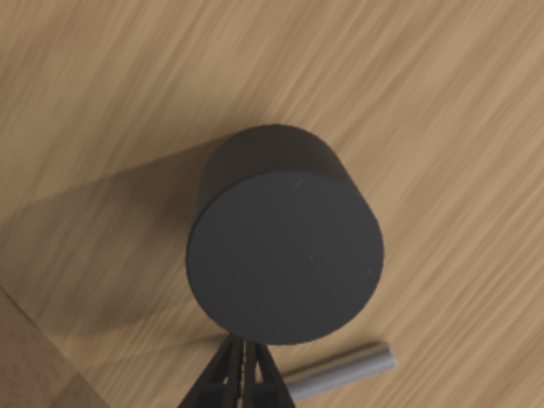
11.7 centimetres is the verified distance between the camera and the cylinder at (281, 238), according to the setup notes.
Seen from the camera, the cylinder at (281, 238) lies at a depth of 11.7 centimetres.
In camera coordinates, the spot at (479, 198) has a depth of 16.3 centimetres.
